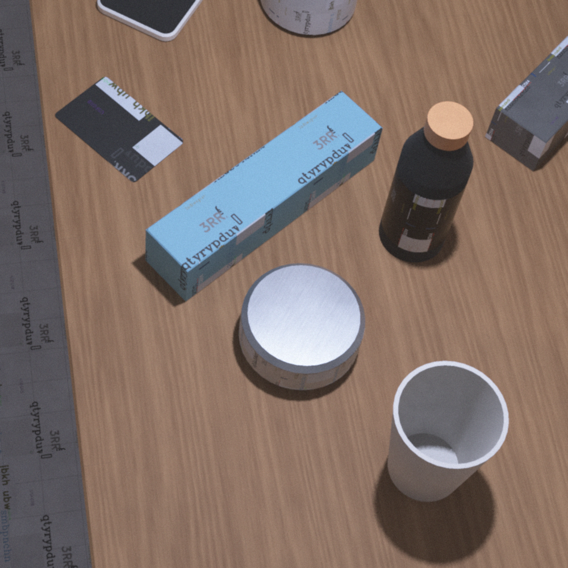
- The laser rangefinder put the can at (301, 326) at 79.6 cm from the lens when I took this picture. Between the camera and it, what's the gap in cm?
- 79.6 cm
